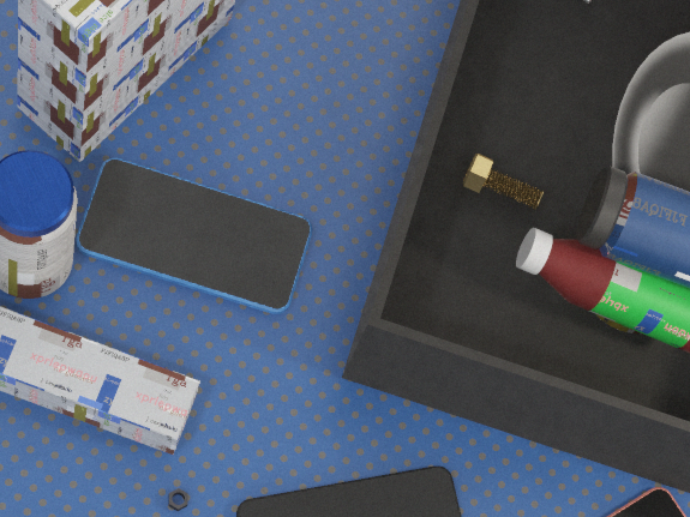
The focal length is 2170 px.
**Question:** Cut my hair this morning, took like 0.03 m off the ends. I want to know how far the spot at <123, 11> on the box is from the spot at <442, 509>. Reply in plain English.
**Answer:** The segment joining the spot at <123, 11> on the box and the spot at <442, 509> has a length of 0.41 m.

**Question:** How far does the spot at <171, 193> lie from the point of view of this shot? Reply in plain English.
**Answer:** The camera is separated from the spot at <171, 193> by 1.55 m.

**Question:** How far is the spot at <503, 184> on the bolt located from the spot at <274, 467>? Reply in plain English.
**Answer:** As the crow flies, the spot at <503, 184> on the bolt to the spot at <274, 467> is 0.27 m.

